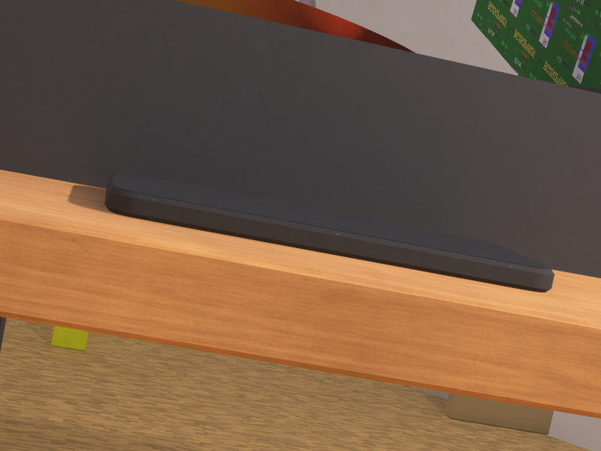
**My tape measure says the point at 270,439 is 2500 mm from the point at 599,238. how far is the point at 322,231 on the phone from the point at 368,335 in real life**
It comes to 51 mm.

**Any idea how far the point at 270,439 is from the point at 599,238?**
Using the given value, 2500 mm.

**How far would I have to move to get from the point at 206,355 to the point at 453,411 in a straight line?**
Straight line: 763 mm.

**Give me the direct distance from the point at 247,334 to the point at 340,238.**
I get 60 mm.

